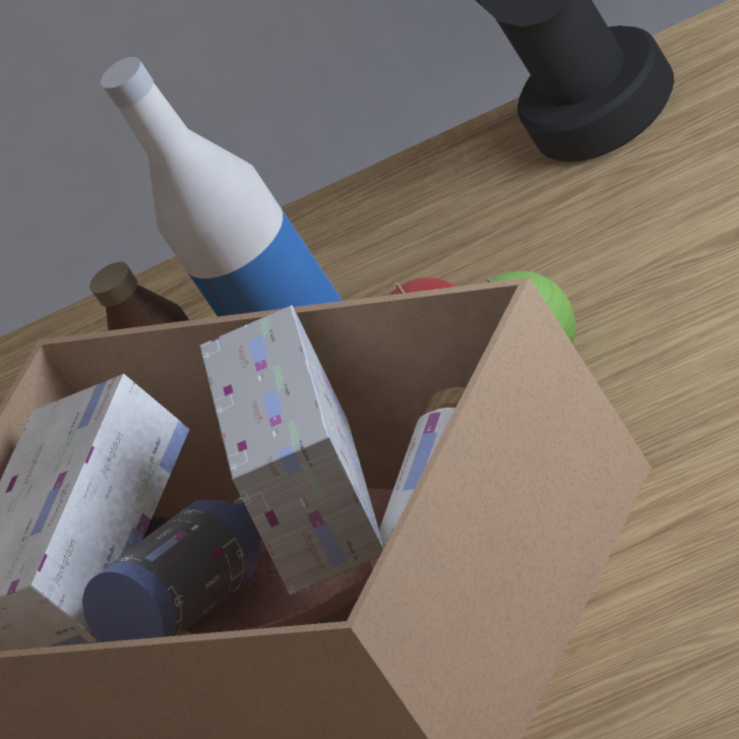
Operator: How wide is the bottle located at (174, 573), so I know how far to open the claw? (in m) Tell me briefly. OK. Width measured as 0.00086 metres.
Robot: About 0.06 metres, going by the photo. Is 0.00086 metres a typo?
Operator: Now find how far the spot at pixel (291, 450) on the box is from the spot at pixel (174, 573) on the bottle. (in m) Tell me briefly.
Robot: Straight line: 0.14 metres.
